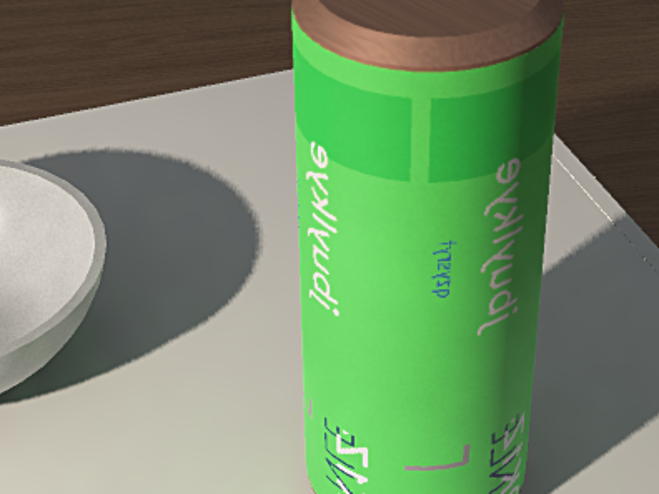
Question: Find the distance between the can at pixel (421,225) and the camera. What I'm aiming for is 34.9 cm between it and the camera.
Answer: About 30.2 cm

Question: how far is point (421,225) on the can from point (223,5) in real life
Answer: About 97.9 cm

